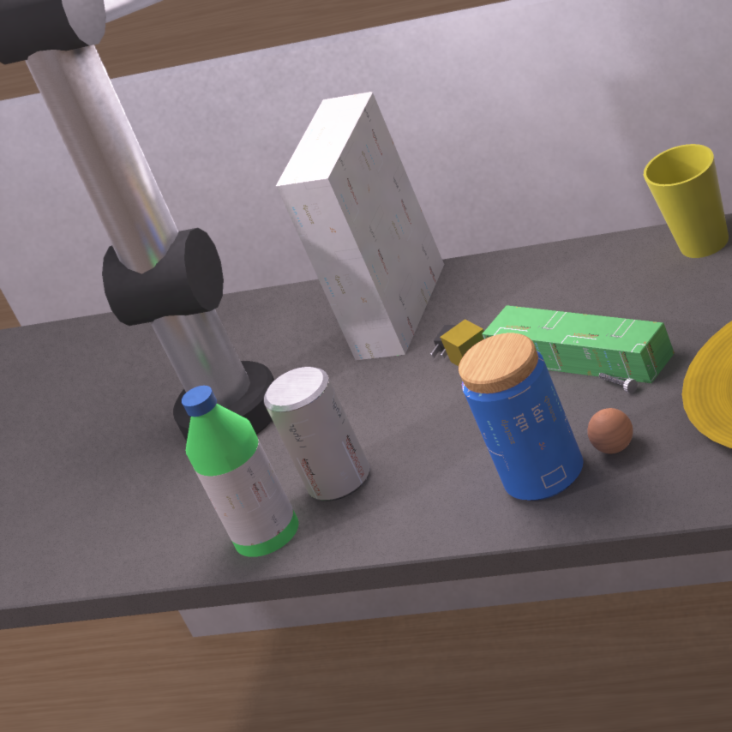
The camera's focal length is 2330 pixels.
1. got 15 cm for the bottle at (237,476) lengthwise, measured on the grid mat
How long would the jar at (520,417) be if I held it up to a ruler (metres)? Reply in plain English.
It's 0.13 m long.
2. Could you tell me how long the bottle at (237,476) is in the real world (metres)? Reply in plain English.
0.15 m end to end.
